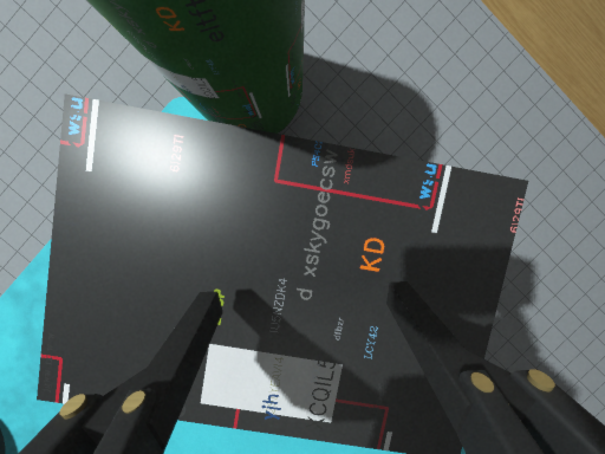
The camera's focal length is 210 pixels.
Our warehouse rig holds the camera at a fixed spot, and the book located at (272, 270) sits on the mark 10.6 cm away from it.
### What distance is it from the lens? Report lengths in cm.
That's 10.6 centimetres.

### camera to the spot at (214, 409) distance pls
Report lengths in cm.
Depth: 11.1 centimetres.

